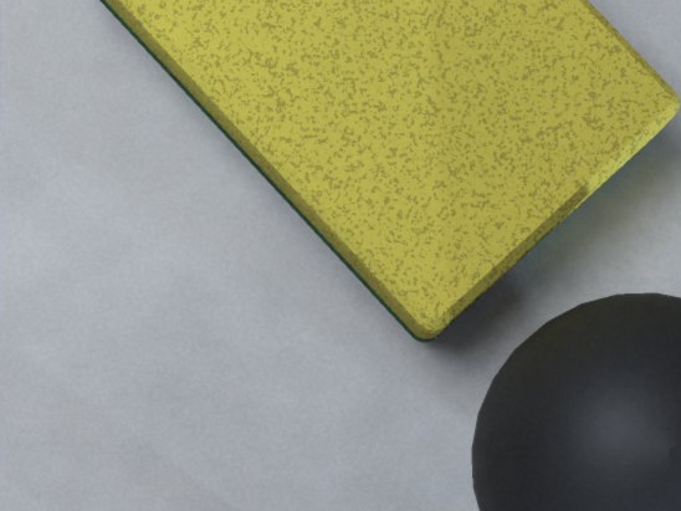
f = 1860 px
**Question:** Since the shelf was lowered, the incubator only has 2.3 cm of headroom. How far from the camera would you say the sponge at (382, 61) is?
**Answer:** The sponge at (382, 61) is at a depth of 38.3 cm.

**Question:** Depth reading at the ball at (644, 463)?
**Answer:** The depth of the ball at (644, 463) is 33.3 cm.

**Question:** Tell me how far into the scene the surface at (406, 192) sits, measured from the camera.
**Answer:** The distance between the lens and the surface at (406, 192) is 37.9 cm.

